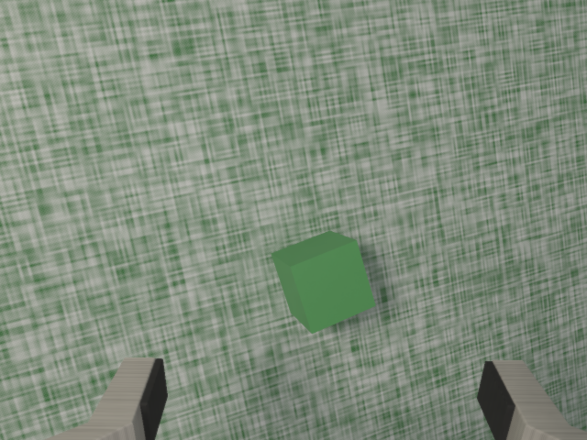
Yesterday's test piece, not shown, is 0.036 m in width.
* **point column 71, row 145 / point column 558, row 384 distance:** 0.281 m
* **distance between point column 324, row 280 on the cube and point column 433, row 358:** 0.094 m
